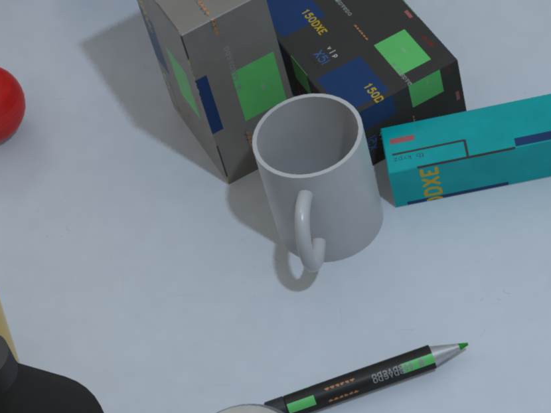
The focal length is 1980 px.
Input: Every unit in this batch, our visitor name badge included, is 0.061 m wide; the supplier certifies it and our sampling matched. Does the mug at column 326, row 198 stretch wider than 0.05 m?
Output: yes
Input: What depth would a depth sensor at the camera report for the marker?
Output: 1.28 m
